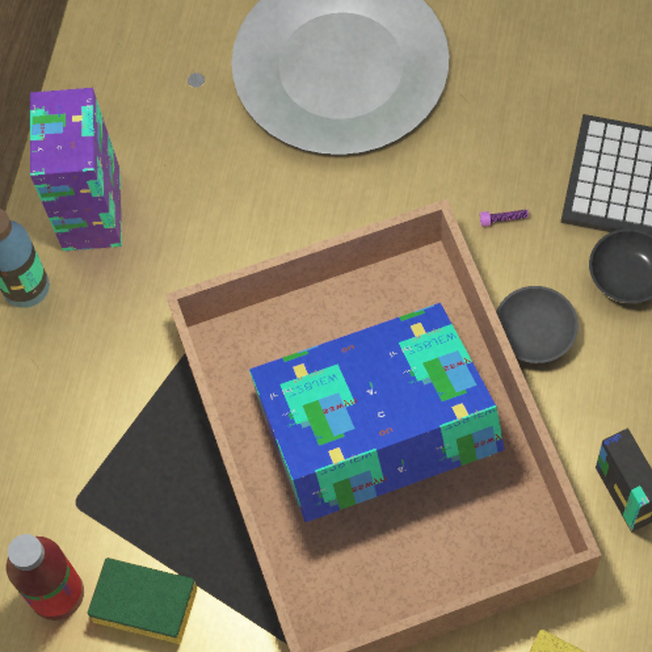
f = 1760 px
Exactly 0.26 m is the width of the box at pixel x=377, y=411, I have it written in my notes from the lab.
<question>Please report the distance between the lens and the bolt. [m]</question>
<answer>2.36 m</answer>
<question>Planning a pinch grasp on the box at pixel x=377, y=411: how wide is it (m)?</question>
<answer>0.26 m</answer>
